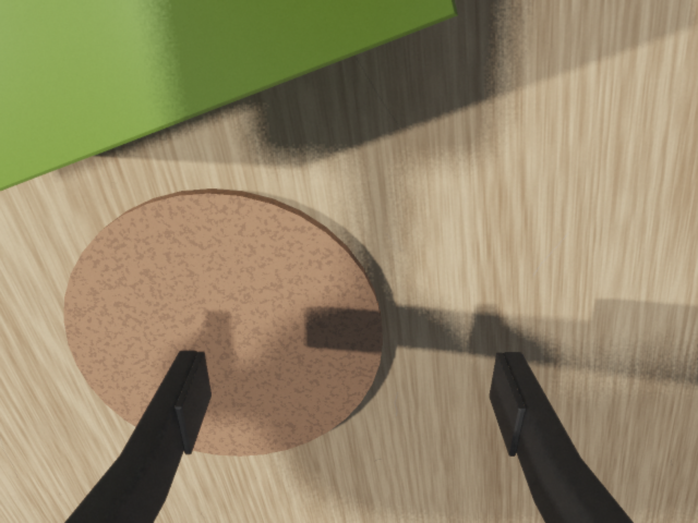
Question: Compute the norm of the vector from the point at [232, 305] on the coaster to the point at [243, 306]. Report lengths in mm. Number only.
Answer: 3

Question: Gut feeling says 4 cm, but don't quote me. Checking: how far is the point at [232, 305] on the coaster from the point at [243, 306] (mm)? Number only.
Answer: 3

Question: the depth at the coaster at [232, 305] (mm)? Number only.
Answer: 141

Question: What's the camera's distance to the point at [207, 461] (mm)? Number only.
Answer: 173

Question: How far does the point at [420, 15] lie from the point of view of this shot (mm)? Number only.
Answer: 67

